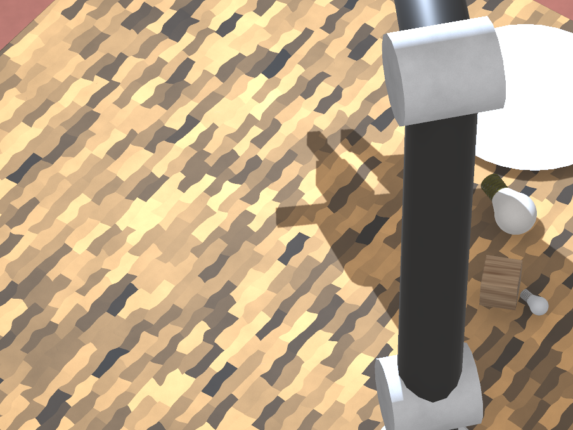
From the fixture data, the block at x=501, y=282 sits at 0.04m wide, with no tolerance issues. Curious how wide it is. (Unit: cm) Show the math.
Physical span ~ 4.0 cm, as given
So the width is 4.0 cm.
